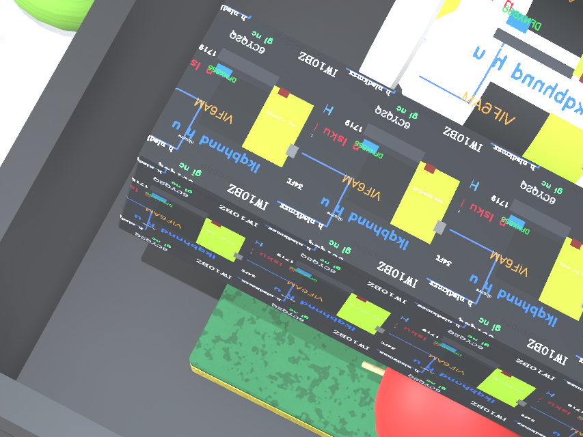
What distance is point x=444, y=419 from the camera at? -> 692 millimetres
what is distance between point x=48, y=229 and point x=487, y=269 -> 186 millimetres
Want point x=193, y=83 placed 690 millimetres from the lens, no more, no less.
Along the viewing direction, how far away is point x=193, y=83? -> 636 millimetres
